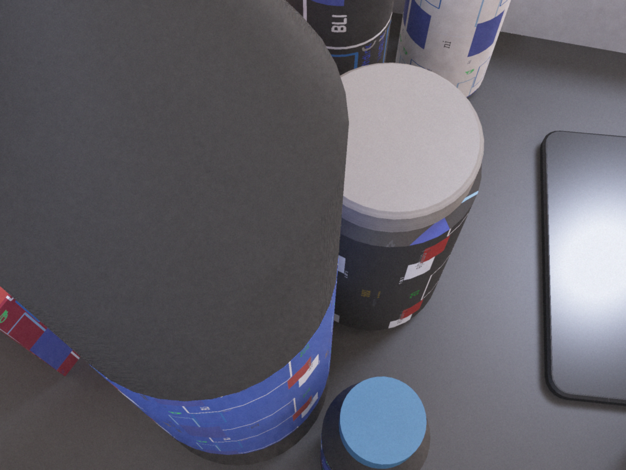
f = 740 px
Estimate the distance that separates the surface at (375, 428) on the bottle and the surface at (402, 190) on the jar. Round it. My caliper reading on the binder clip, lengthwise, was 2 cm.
8 cm

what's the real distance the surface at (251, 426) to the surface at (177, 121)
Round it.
17 cm

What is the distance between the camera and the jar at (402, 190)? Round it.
26 cm

